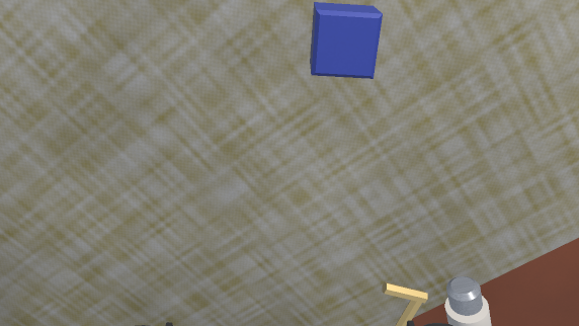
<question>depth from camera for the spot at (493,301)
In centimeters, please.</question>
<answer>20.6 centimeters</answer>
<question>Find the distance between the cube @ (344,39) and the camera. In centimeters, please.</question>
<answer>12.7 centimeters</answer>
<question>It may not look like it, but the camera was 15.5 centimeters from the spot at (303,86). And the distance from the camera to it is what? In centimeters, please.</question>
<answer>15.5 centimeters</answer>
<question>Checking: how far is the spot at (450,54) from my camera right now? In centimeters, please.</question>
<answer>14.8 centimeters</answer>
